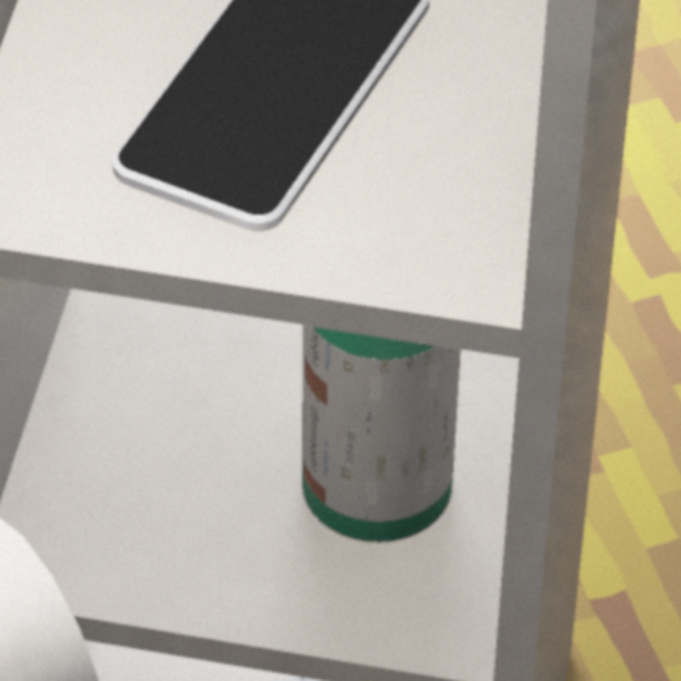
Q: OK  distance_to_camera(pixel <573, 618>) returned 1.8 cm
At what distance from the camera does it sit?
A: 1.8 cm can't be right. It looks like about 1.78 metres.
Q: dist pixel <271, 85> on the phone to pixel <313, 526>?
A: 0.23 metres.
